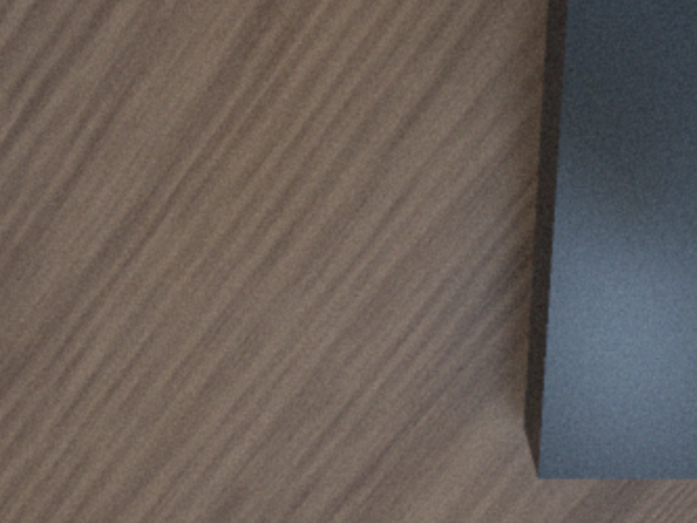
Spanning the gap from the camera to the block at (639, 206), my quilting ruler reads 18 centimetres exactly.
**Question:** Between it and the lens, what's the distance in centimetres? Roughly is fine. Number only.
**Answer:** 18

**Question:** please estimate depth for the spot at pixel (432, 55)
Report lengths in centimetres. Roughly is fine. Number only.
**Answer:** 19

